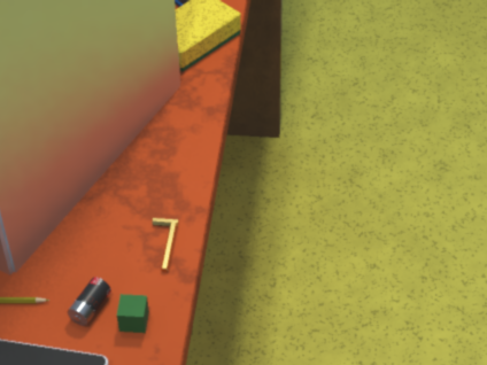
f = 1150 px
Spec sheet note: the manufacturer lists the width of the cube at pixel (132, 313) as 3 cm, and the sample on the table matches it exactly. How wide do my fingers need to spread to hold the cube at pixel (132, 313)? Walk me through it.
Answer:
Actual size ≈ 3.0 cm, as given
There's nothing to calculate: the width is 3.0 cm.
